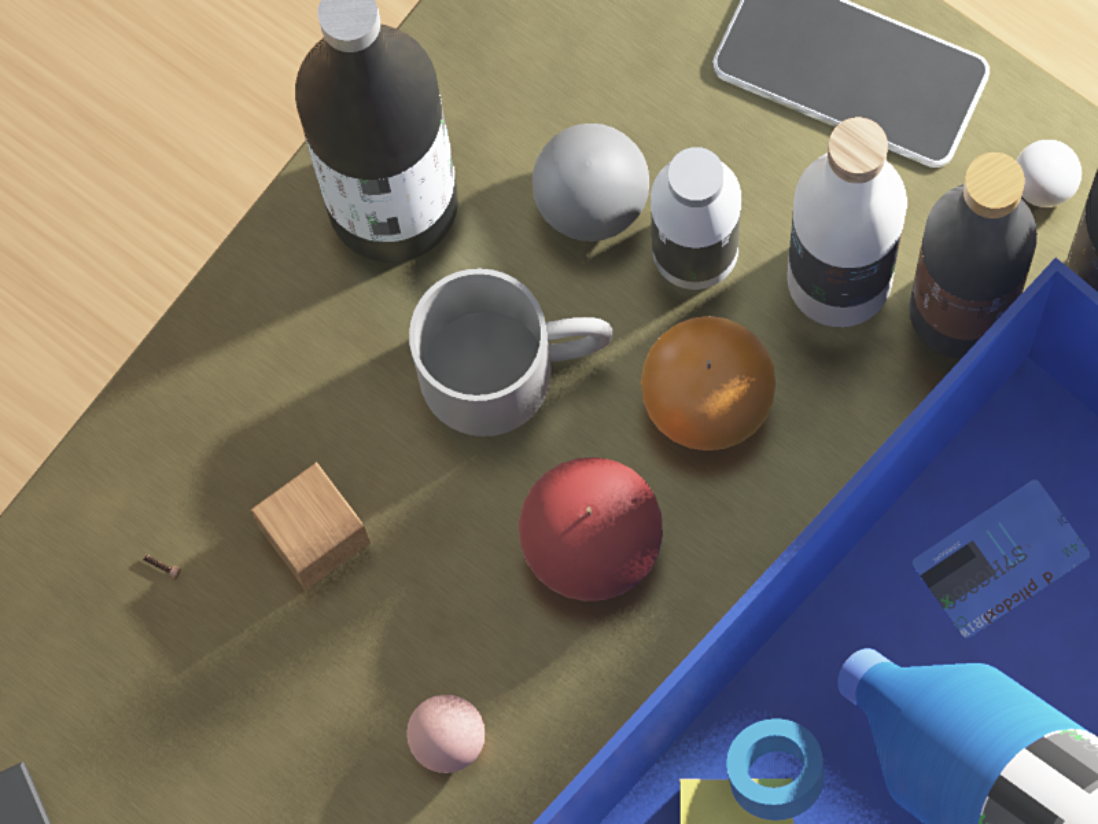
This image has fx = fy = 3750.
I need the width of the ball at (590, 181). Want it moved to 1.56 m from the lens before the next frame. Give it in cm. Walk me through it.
Depth: about 210.6 cm
Opposite edges: (549, 223), (630, 142)
Span in the image = sqrt((630 - 549)^2 + (223 - 142)^2) = 115 px
Actual span = depth * span in the image / focal length = 210.6 * 115 / 3750 = 6.5 cm
